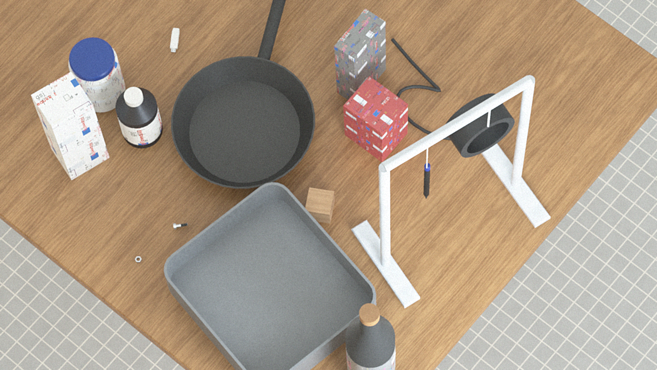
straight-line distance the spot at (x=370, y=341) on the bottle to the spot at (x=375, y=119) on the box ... 0.4 meters
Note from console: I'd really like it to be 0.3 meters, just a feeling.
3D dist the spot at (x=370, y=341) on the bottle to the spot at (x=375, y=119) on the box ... 0.4 meters
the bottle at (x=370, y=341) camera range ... 3.2 meters
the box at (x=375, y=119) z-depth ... 3.5 meters
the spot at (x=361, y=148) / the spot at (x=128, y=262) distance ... 0.4 meters
